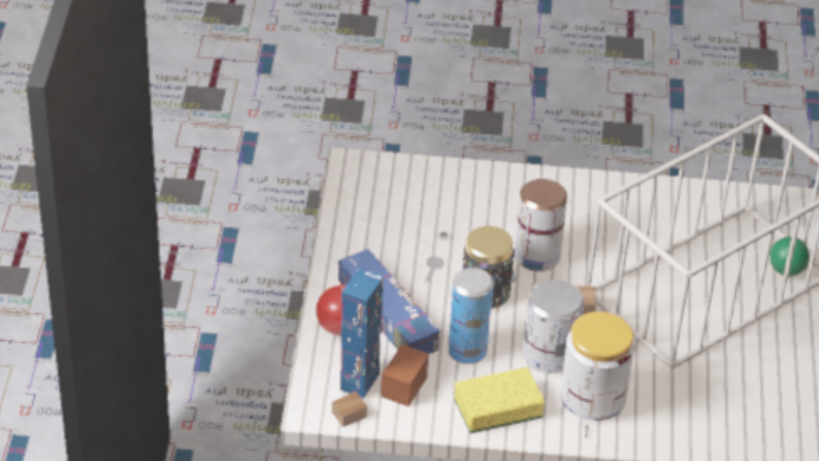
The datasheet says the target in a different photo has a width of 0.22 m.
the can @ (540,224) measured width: 0.06 m
